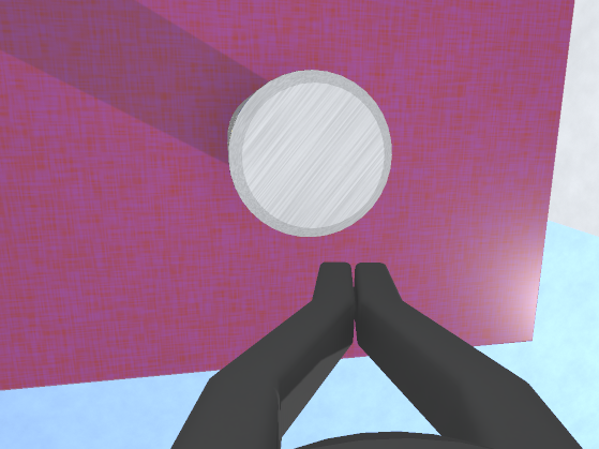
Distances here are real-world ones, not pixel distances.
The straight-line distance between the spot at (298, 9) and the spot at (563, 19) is 0.169 m.
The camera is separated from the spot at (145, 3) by 0.243 m.
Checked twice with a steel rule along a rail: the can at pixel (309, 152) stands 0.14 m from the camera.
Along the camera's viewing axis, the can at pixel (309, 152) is 0.14 m out.
